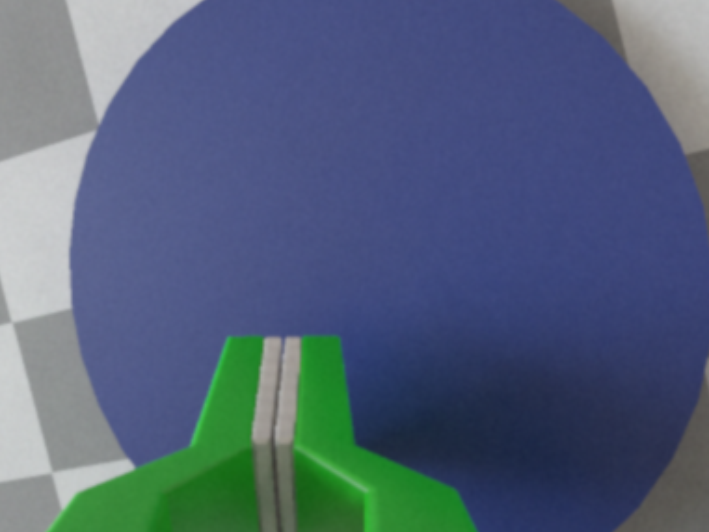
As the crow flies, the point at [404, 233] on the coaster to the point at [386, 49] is 0.027 m.
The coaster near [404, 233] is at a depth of 0.129 m.
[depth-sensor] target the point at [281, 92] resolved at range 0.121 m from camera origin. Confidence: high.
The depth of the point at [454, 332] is 0.118 m.
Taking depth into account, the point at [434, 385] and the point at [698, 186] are 0.043 m apart.
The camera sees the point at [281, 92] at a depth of 0.121 m.
